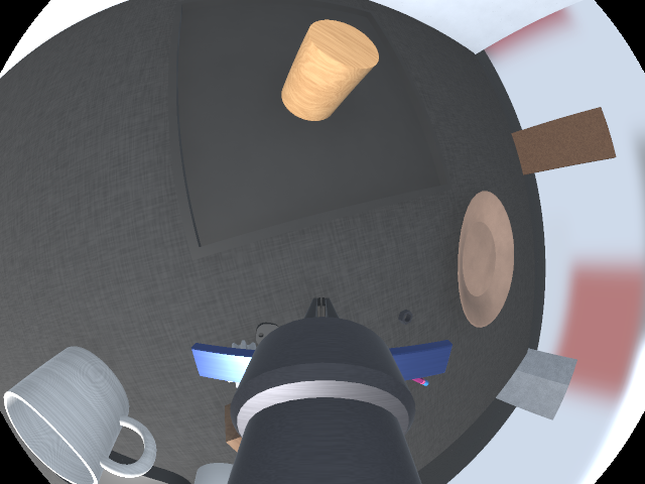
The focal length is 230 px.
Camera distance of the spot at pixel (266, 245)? around 16.3 cm
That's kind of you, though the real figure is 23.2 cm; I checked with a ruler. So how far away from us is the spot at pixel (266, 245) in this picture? 23.2 cm
